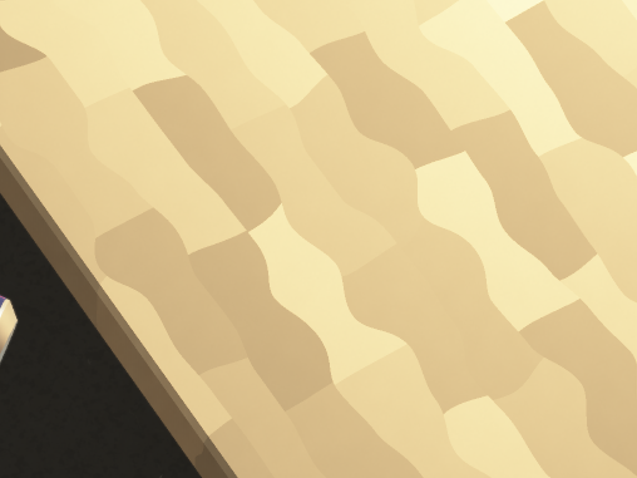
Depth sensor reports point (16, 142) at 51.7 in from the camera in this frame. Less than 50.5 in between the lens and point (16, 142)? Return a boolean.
false
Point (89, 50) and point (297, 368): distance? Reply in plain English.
I get 5.8 in.
